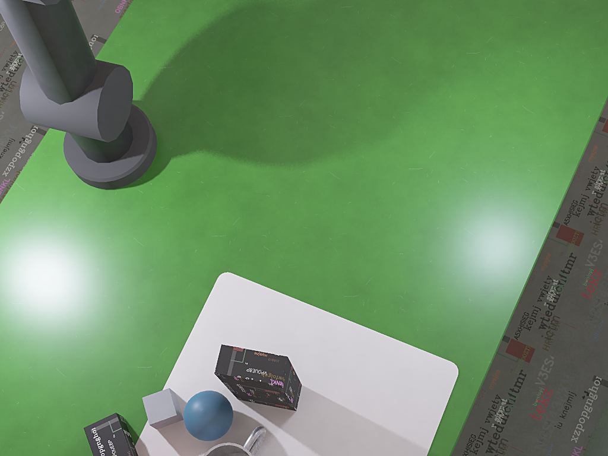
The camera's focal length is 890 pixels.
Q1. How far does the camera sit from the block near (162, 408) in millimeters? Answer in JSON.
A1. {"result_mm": 1194}

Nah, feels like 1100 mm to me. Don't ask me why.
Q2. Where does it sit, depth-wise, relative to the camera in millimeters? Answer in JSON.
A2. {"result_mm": 1194}

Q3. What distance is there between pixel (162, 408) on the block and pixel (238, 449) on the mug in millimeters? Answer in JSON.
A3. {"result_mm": 118}

